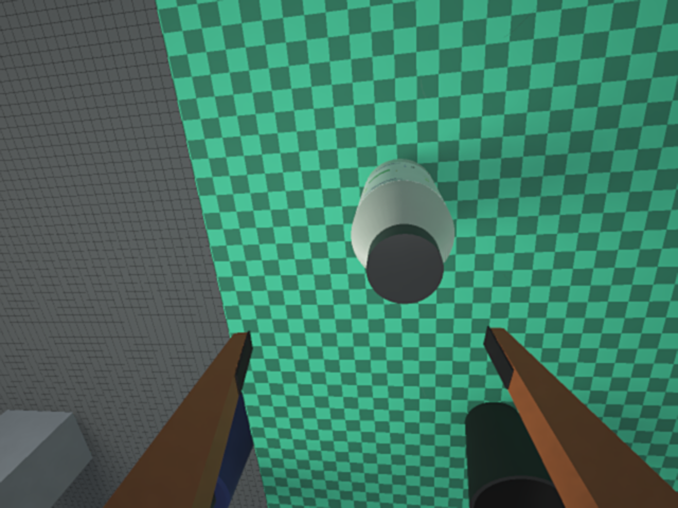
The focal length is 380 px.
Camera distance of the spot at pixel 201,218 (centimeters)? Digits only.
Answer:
107.7
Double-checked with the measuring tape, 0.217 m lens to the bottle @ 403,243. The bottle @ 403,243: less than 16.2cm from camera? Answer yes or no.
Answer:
no
